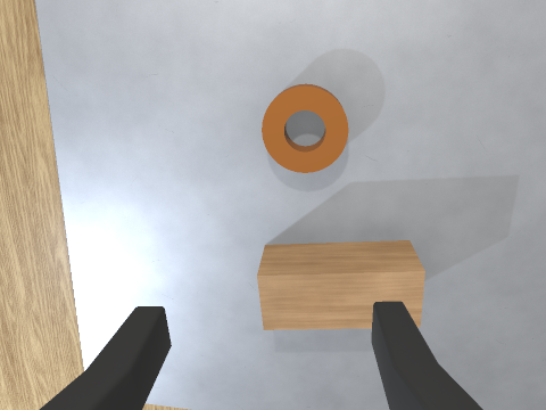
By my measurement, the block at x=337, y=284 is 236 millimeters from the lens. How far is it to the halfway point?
118 millimeters
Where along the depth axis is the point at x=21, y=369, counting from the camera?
1145 millimeters
